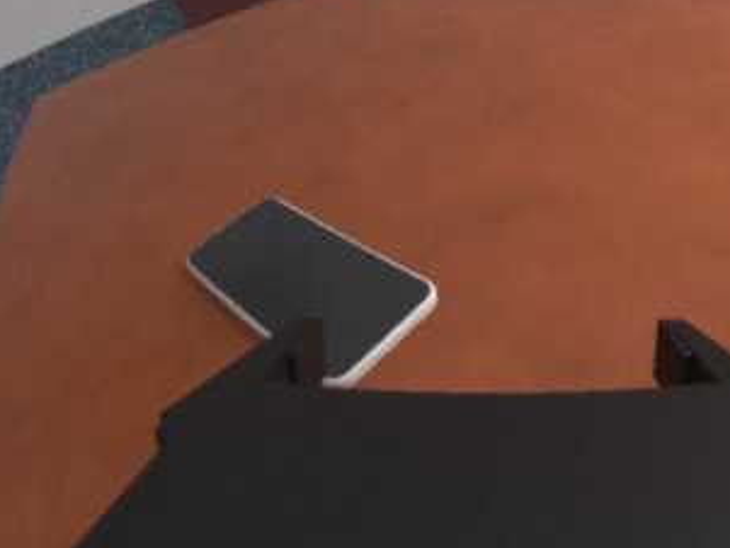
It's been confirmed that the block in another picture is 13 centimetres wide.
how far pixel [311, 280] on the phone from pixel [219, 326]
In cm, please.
around 5.9 centimetres

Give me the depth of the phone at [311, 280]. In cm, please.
around 32.6 centimetres

